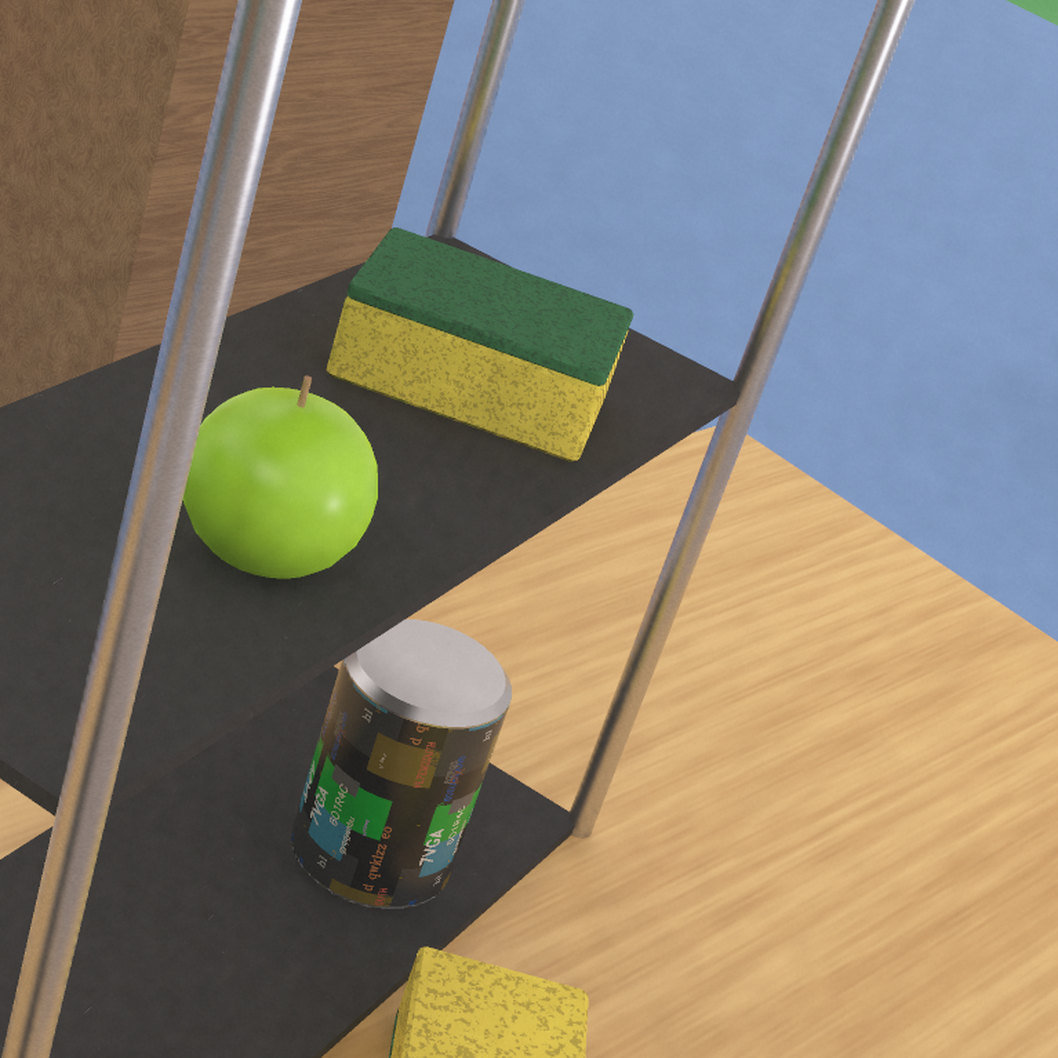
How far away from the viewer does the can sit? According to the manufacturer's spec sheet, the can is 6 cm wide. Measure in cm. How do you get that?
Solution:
Physical size ≈ 6.0 cm (your figure)
Edge pixels: (319, 737), (478, 790)
Size in the image = sqrt((478 - 319)^2 + (790 - 737)^2) = 168 px
Focal length ≈ 2190 px
Distance = focal length * physical size / size in the image = 2190 * 6.0 / 168 = 78.2 cm
